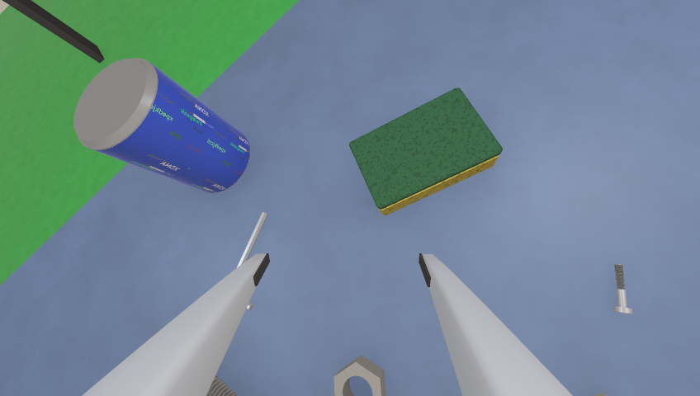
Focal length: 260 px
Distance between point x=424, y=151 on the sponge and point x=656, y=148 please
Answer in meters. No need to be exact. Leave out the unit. 0.15
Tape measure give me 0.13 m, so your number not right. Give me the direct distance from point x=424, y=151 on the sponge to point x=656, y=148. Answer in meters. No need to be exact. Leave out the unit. 0.13
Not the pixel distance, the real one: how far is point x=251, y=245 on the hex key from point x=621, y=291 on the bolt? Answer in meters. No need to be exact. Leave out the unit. 0.23
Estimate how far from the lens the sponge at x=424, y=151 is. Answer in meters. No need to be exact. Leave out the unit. 0.16
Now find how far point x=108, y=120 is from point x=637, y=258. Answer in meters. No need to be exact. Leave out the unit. 0.3
